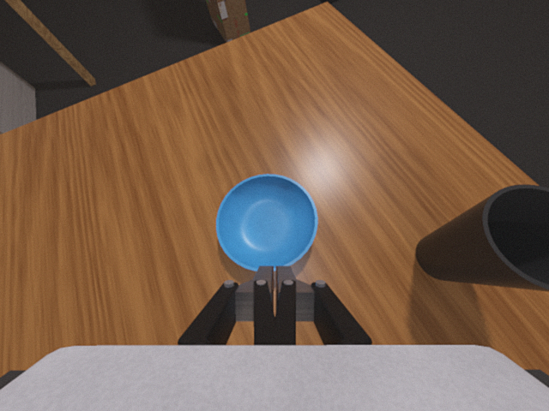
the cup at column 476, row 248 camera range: 14.9 cm
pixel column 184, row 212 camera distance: 28.4 cm
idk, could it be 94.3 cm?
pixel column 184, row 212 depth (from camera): 28.4 cm
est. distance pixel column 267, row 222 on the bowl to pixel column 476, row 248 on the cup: 19.1 cm
